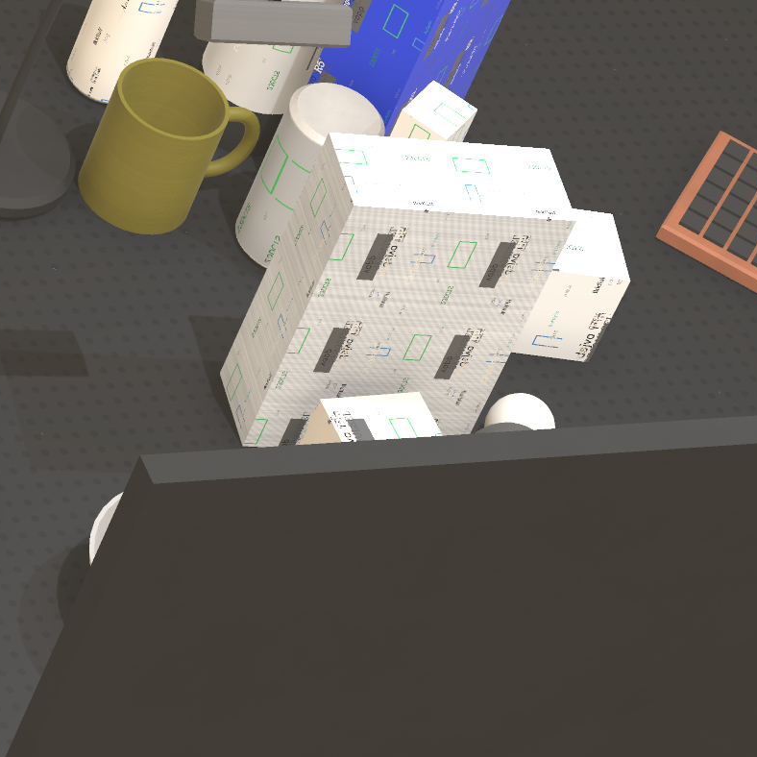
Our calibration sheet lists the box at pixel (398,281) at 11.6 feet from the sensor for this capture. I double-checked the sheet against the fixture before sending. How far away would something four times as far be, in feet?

46.4

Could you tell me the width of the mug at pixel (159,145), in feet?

0.3

